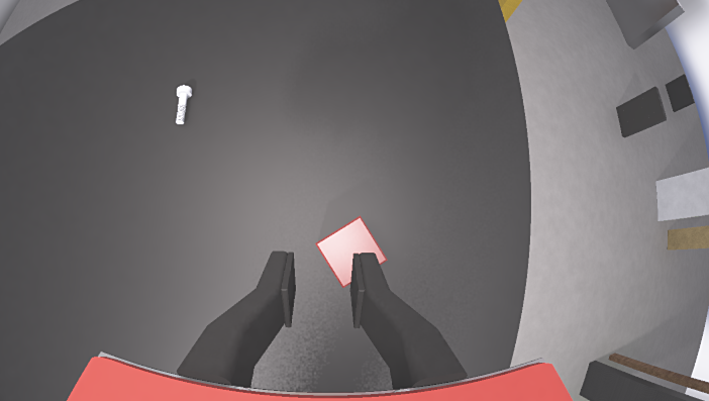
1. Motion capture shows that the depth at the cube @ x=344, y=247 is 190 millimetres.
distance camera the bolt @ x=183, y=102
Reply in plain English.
The camera is 219 millimetres from the bolt @ x=183, y=102.
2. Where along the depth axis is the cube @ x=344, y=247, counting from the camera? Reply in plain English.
Using the given value, 190 millimetres.
